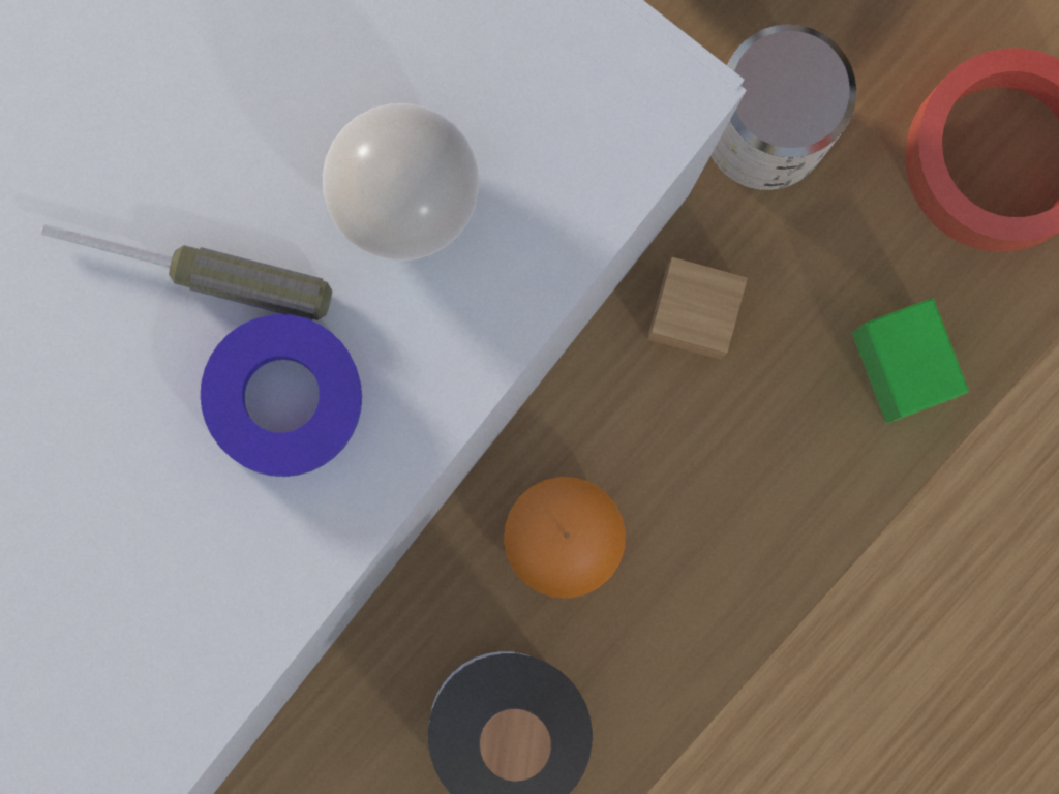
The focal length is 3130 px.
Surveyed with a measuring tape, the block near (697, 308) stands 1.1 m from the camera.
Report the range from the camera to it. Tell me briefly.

1.1 m from the camera.

